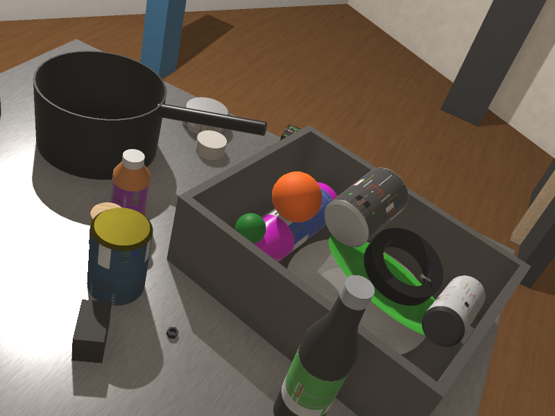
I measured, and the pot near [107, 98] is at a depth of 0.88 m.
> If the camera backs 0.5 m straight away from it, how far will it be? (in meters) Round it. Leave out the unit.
1.38
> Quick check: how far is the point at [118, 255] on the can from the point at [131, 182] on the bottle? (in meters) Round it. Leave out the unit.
0.13
